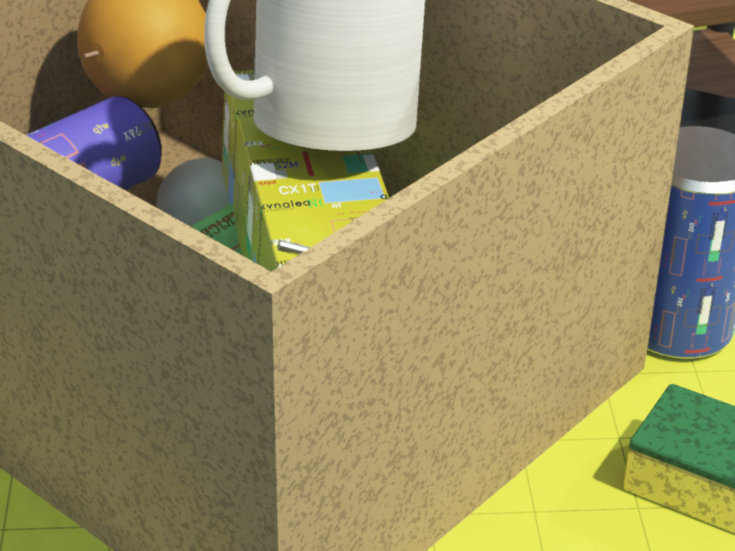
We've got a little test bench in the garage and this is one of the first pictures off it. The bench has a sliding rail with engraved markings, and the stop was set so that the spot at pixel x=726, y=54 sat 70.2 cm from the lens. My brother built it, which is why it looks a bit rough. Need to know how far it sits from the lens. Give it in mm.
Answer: 702 mm
